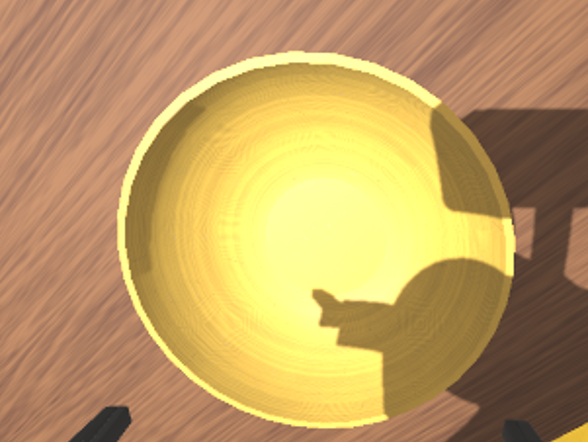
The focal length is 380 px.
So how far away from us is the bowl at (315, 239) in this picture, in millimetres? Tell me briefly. 194 mm, roughly.
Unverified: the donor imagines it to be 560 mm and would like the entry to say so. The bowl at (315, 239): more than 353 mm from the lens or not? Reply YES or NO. NO
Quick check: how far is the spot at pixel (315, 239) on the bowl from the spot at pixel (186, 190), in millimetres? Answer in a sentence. I'd say 64 mm.
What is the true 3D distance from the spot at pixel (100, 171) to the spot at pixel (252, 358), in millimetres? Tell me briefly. ~122 mm
